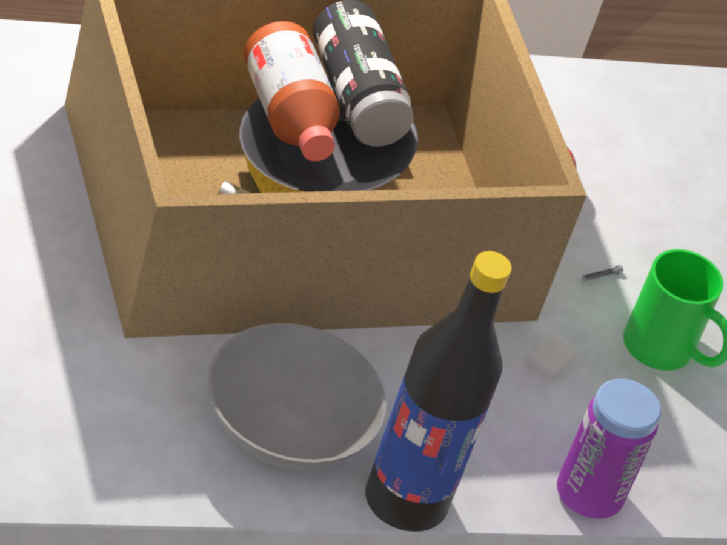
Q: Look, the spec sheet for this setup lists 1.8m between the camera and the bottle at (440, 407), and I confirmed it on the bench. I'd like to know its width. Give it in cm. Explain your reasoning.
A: Distance from the camera ≈ 180.0 cm (from the question)
Edge pixels: (404, 375), (489, 405)
Size in pixels = √((489 - 404)² + (405 - 375)²) = 90 px
Focal length ≈ 2890 px
Actual size = distance from the camera · size in pixels / focal length = 180.0 · 90 / 2890 = 5.6 cm
